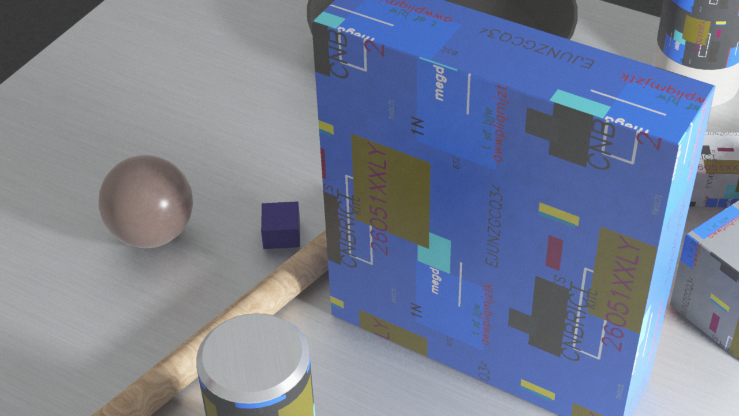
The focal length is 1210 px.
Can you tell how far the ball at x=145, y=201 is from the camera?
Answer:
88.7 centimeters
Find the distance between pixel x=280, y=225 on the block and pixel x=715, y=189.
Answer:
33.6 centimeters
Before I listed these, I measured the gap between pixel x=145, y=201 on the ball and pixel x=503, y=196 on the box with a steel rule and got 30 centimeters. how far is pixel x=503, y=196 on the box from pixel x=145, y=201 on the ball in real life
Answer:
30 centimeters
